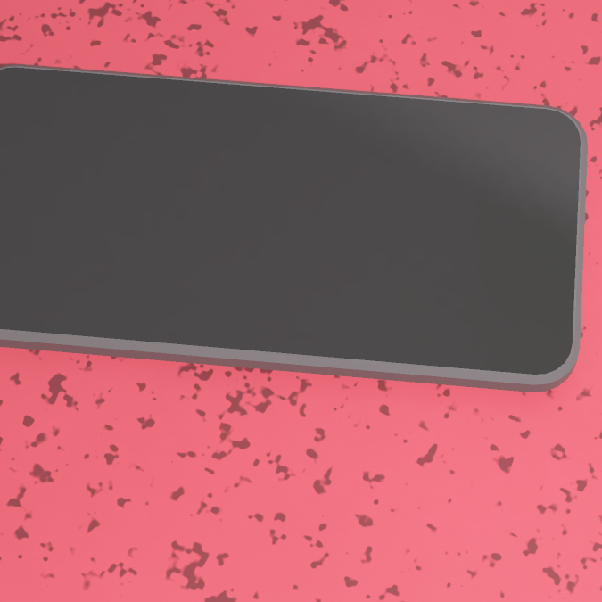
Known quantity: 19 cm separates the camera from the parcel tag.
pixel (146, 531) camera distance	43.6 cm
